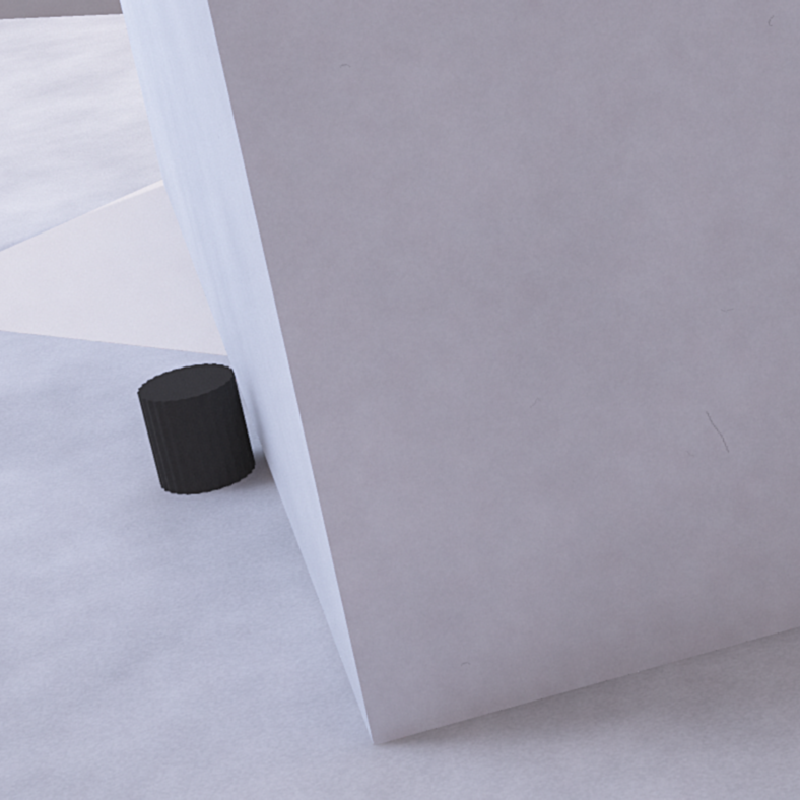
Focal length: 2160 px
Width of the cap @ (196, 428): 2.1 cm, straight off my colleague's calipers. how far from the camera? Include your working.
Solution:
Real span = 2.1 cm (from the question)
Edges: (149, 441), (243, 417)
Apparent span = sqrt((243 - 149)^2 + (441 - 417)^2) = 97 px
Depth = focal length * real span / apparent span = 2160 * 2.1 / 97 = 46.8 cm
